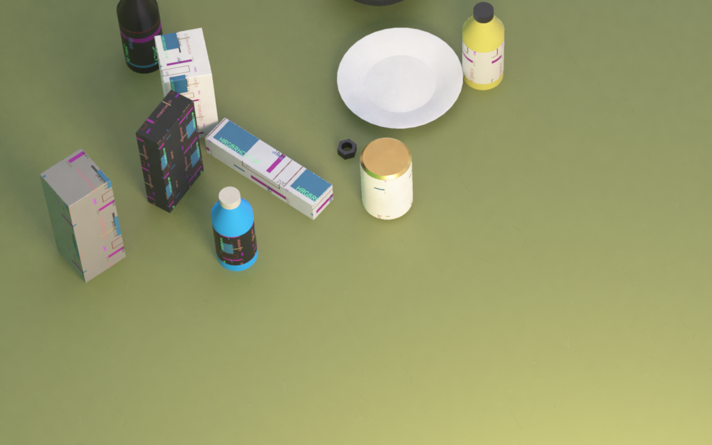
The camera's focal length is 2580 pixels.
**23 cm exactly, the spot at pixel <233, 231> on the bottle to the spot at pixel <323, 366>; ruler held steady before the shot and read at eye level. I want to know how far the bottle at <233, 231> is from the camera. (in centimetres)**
366 centimetres.

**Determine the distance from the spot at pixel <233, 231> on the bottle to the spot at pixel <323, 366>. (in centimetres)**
23 centimetres.

